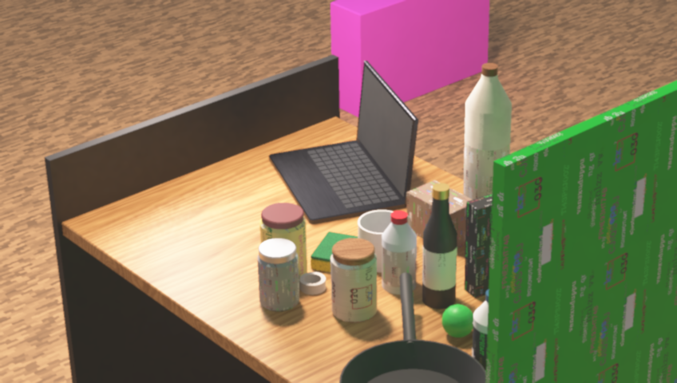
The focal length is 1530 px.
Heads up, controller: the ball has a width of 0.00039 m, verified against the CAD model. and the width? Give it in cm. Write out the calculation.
0.00039 m can't be right, so I'll go by the picture.
Depth ≈ 261.2 cm
Opposite edges: (441, 321), (473, 321)
Size in the image = 473 − 441 = 32 px
True size = depth × size in the image / focal length = 261.2 × 32 / 1530 = 5.5 cm
